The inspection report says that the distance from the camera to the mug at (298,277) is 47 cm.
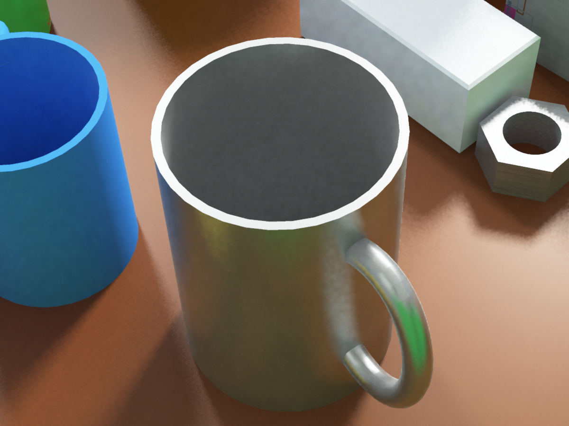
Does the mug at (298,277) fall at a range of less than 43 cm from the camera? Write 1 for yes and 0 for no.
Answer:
0
